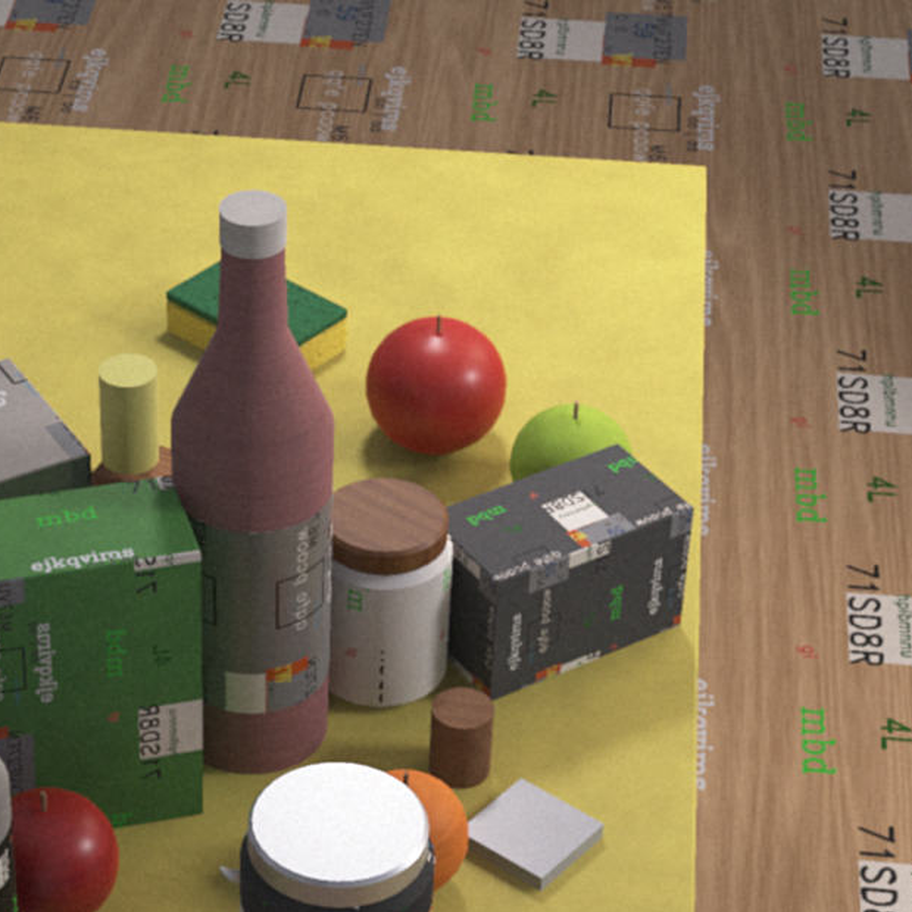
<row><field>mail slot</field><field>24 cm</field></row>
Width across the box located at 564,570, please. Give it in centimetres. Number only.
13
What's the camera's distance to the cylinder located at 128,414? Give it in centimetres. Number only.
149
